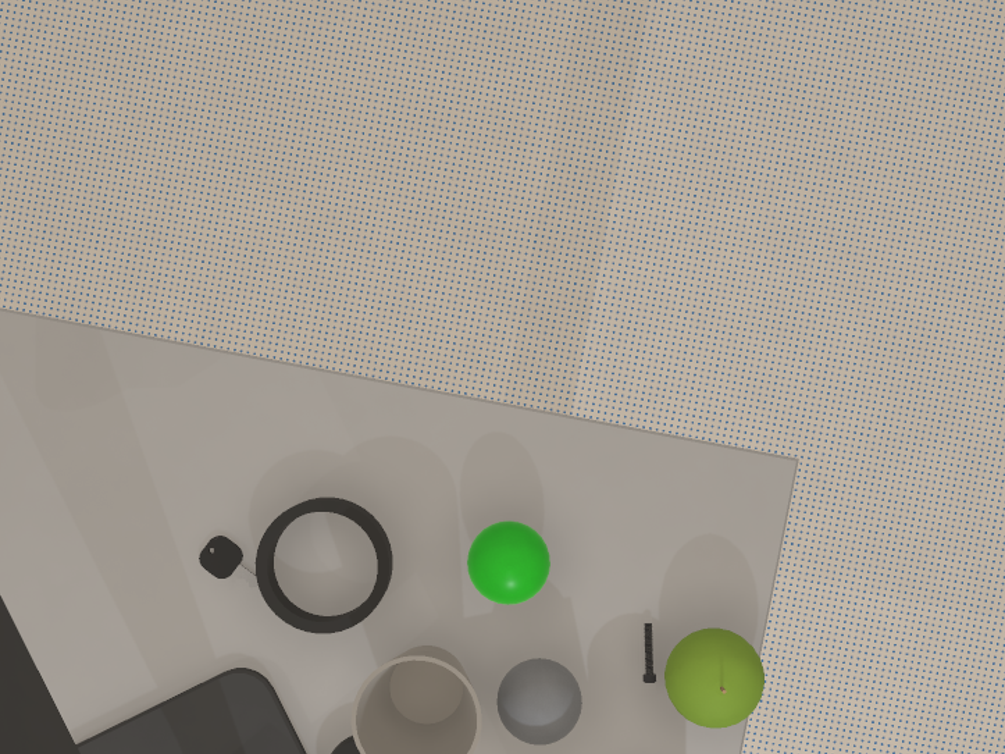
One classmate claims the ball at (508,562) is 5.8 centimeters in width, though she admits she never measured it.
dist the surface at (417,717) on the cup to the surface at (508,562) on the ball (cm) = 14.2
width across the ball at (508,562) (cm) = 5.5
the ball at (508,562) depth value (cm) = 83.6
